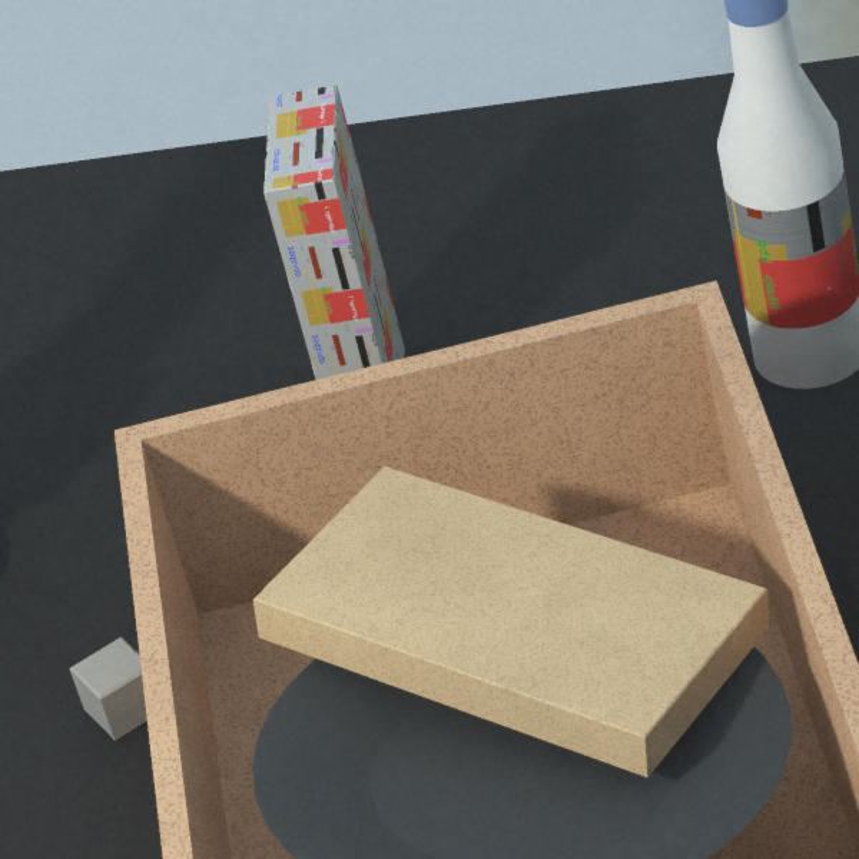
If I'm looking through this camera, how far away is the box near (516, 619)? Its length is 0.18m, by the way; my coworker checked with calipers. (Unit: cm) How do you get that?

True span = 18.0 cm (your figure)
Edges: (312, 541), (719, 687)
Span in pixels = sqrt((719 - 312)^2 + (687 - 541)^2) = 432 px
Focal length: about 3310 px
Depth = focal length * true span / span in pixels = 3310 * 18.0 / 432 = 137.9 cm
